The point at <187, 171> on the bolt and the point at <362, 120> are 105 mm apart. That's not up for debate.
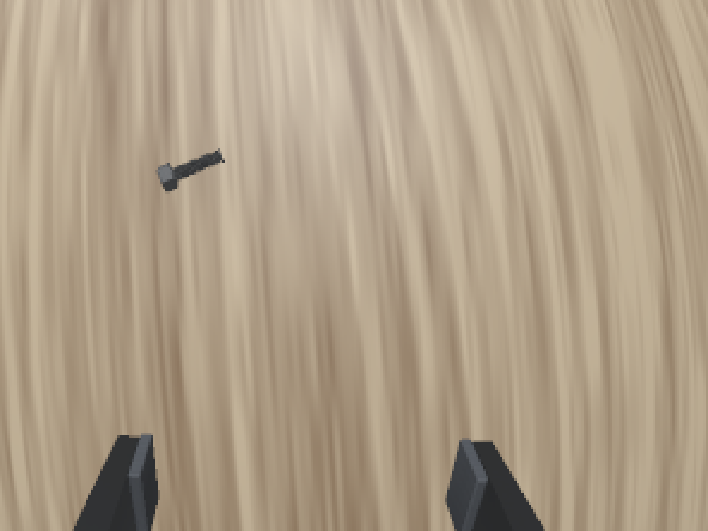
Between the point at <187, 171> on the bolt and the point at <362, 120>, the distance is 105 mm.
